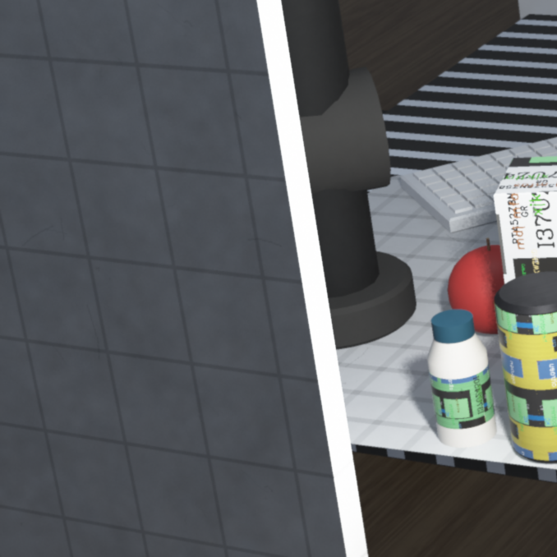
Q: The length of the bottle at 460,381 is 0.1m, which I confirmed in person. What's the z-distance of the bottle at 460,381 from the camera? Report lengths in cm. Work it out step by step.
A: Real span ≈ 10.0 cm (from the question)
Edge pixels: (450, 309), (469, 446)
Span in the image = √((469 - 450)² + (446 - 309)²) = 138 px
Focal length ≈ 2440 px
Distance from the camera = focal length × real span / span in the image = 2440 × 10.0 / 138 = 176.8 cm
